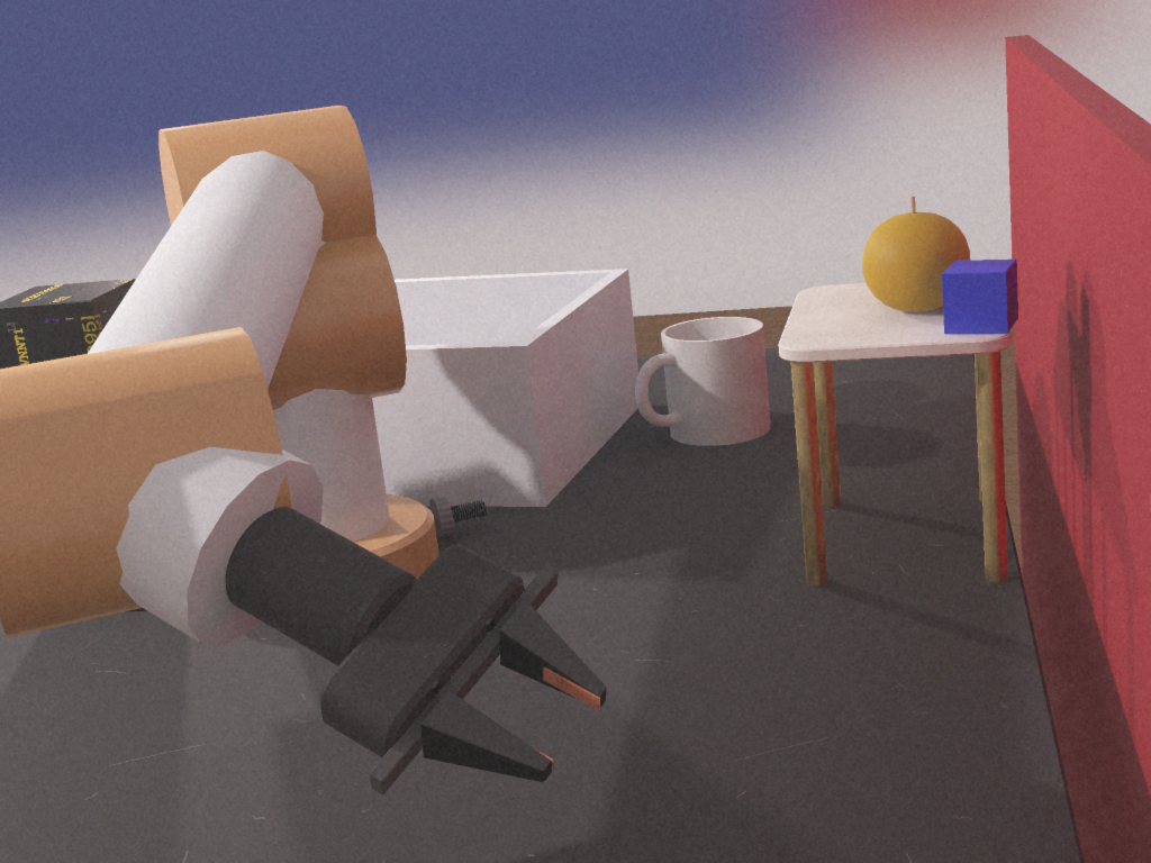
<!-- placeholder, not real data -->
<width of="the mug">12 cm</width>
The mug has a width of 10.4 cm.
